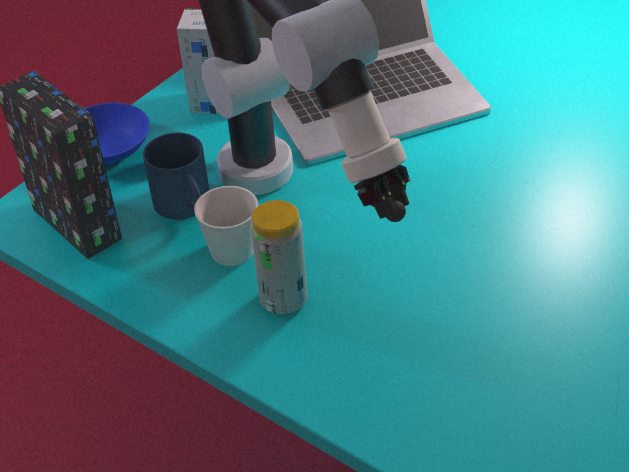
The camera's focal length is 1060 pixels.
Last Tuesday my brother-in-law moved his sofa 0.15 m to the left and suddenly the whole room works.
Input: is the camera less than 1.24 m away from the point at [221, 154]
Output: no
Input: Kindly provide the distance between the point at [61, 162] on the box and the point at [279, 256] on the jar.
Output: around 0.31 m
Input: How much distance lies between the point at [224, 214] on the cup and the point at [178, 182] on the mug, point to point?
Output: around 0.08 m
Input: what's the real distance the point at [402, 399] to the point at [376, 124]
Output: around 0.33 m
